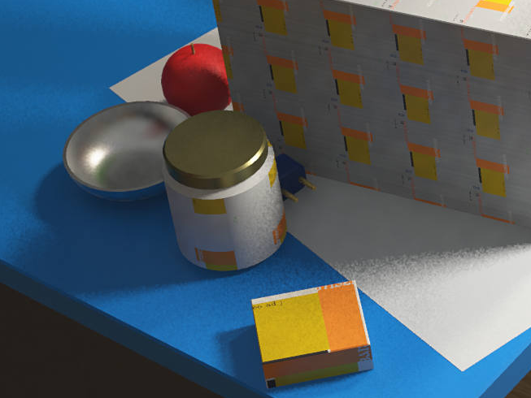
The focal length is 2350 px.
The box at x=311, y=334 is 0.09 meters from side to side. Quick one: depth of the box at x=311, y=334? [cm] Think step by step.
True size = 9.0 cm (given)
Endpoints: (259, 344), (365, 324)
Apparent size = √((365 - 259)² + (344 - 324)²) = 108 px
Depth = focal length × true size / apparent size = 2350 × 9.0 / 108 = 195.8 cm
